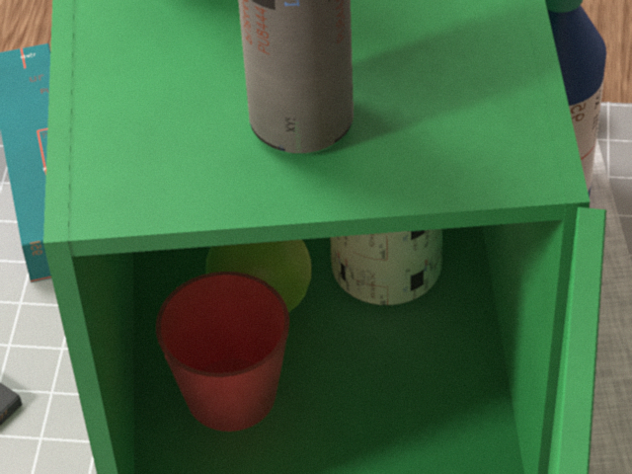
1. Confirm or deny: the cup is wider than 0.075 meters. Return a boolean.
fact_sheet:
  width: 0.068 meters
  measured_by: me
False
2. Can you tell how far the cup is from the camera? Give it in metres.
1.039 meters
